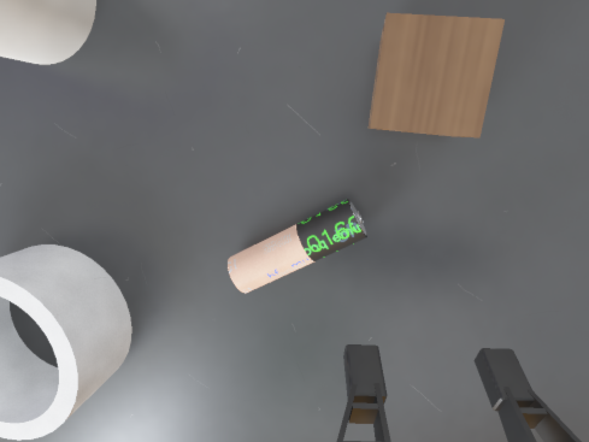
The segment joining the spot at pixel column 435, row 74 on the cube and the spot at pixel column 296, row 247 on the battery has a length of 9.4 cm.
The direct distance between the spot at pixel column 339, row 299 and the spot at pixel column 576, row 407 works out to 13.4 cm.
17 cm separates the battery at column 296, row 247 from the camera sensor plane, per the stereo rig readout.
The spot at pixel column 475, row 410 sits 19.4 cm from the camera.
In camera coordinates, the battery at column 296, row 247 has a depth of 17 cm.
